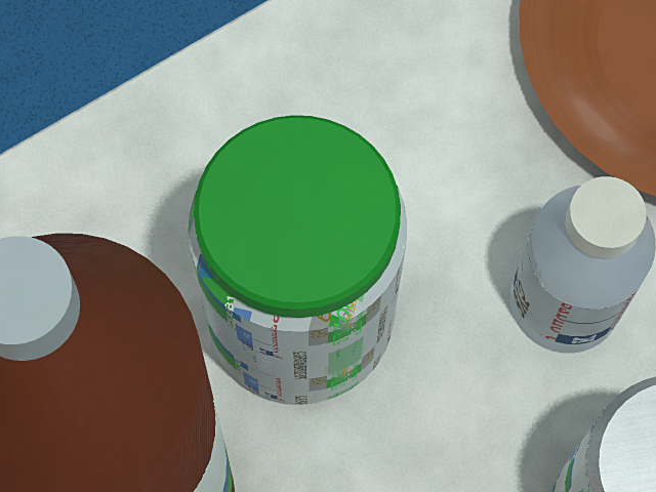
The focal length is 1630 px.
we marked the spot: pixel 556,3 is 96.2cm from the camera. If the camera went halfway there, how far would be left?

48.1cm

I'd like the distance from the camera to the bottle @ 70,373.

55.1cm

